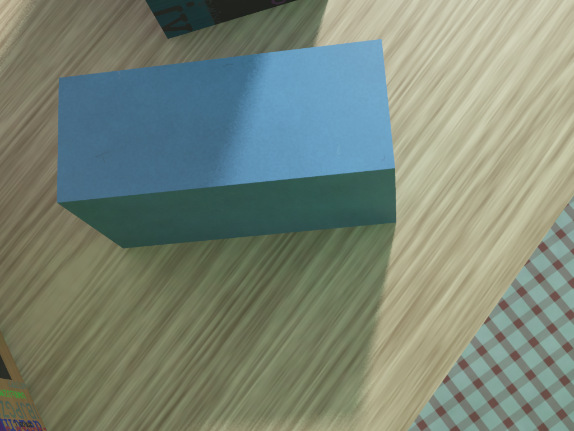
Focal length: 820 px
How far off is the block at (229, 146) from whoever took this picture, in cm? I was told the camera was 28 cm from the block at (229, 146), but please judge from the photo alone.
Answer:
22.2 cm
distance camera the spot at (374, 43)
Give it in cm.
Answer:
22.4 cm
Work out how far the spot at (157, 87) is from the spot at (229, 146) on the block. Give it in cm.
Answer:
2.8 cm
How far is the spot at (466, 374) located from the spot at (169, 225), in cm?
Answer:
80.5 cm
